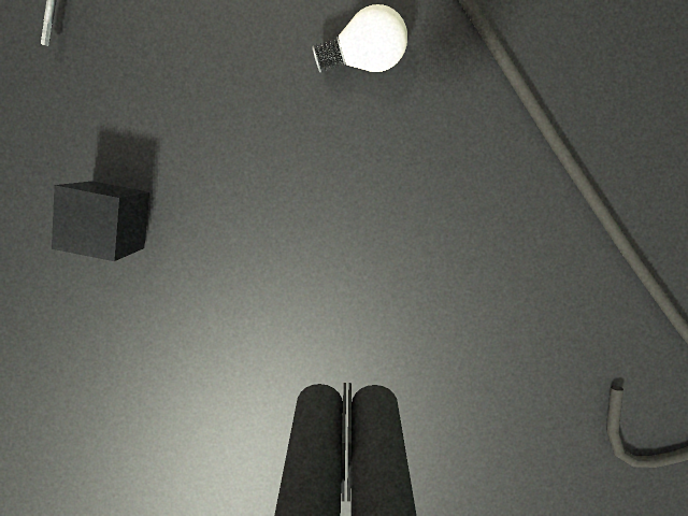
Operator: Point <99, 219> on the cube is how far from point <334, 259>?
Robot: From point <99, 219> on the cube to point <334, 259> it is 109mm.
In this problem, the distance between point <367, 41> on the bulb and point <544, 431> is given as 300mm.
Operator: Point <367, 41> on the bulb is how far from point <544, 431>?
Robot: Going straight from point <367, 41> on the bulb to point <544, 431> covers 300mm.
